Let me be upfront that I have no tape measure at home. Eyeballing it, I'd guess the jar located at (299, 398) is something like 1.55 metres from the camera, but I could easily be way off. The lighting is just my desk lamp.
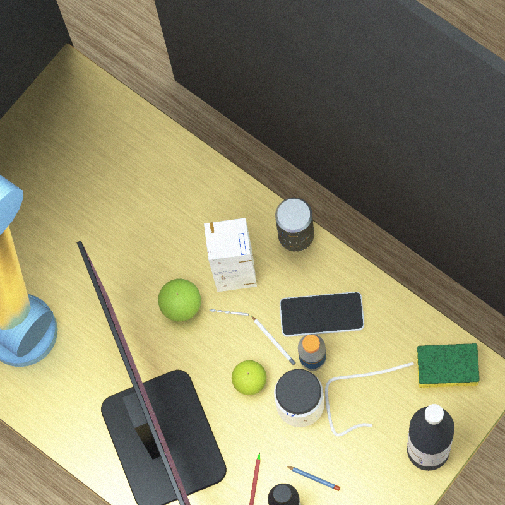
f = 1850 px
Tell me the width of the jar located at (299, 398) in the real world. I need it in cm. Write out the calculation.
Depth ≈ 318.5 cm
Edges: (276, 402), (322, 393)
Size in the image = √((322 - 276)² + (402 - 393)²) = 47 px
Actual size = depth · size in the image / focal length = 318.5 · 47 / 1850 = 8.1 cm
